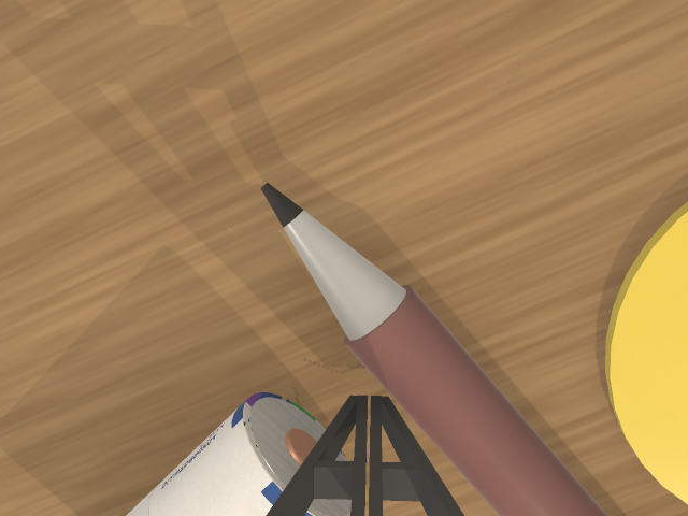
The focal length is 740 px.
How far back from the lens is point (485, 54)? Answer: Approximately 5.8 inches.
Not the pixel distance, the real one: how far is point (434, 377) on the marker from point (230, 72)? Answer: Approximately 2.9 inches.
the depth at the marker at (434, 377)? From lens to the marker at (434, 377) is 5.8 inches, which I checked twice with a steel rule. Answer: 5.8 inches.
